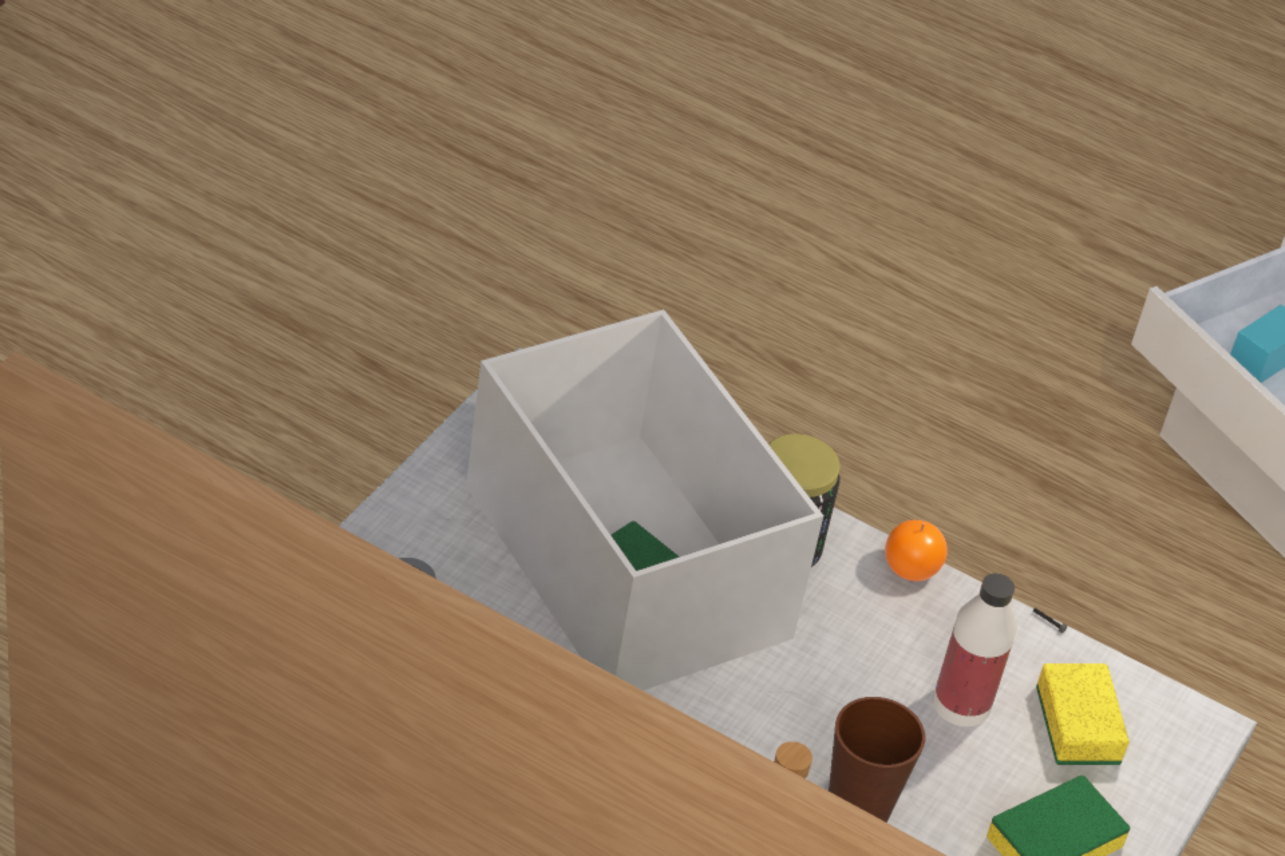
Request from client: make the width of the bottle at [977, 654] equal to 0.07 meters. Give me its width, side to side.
0.05 meters

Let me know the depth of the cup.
2.64 meters

